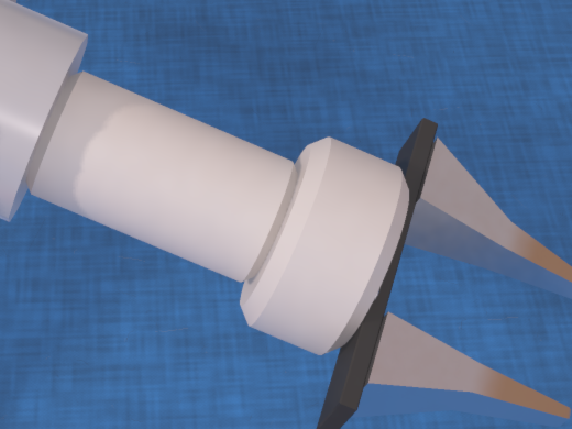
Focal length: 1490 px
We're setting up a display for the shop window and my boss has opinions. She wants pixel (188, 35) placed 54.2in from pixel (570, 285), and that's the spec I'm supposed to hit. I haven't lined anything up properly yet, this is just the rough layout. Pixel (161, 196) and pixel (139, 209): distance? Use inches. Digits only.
0.3
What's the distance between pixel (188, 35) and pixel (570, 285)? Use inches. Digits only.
25.8
